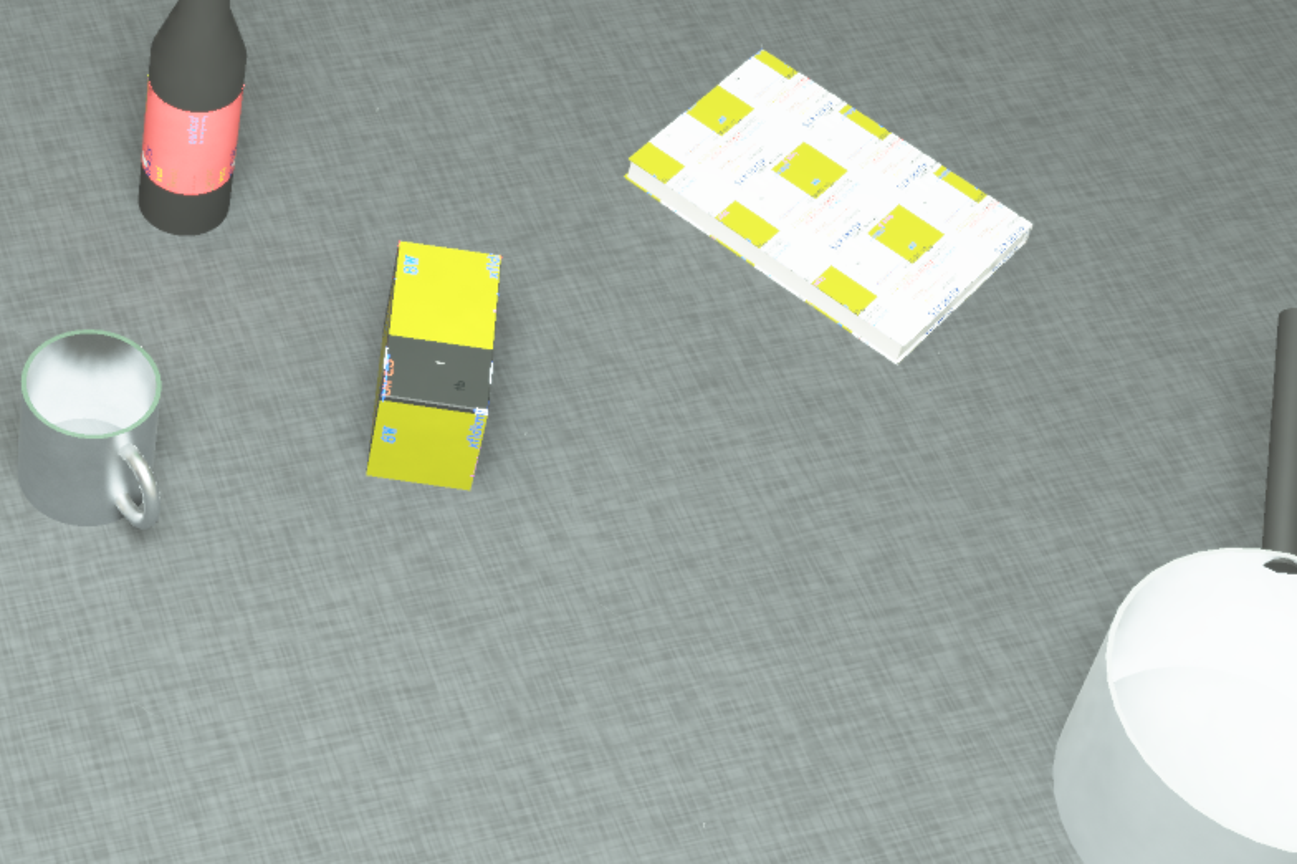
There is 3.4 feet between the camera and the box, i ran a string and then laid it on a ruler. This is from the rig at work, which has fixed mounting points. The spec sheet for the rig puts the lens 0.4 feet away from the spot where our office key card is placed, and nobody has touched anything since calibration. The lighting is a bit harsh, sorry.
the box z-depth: 3.4 feet
